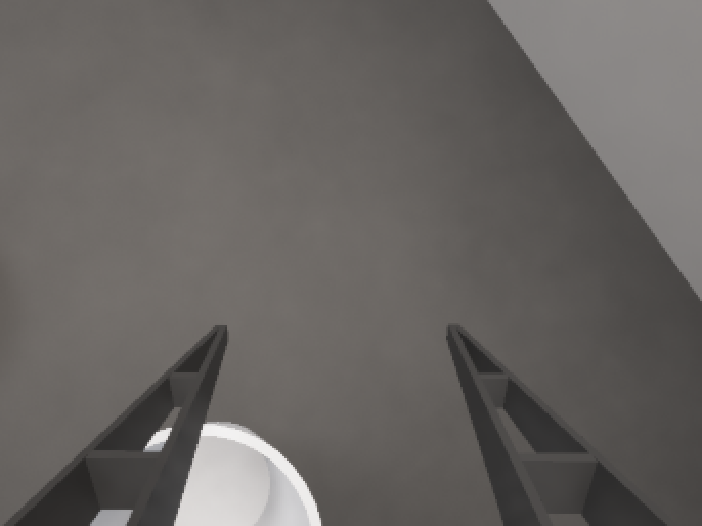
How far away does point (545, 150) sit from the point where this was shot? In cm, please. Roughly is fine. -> 28
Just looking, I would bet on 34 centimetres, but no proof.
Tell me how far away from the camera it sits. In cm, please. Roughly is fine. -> 28
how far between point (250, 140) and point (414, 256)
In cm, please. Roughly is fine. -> 10
